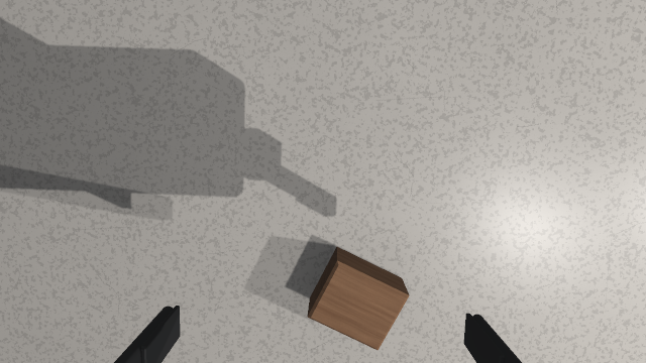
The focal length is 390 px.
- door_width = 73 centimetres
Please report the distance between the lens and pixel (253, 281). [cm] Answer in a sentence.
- I'd say 21.1 cm.
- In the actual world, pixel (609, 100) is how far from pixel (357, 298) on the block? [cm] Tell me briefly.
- About 15.8 cm.
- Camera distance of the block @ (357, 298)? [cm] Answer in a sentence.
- The block @ (357, 298) sits about 18.6 cm away.
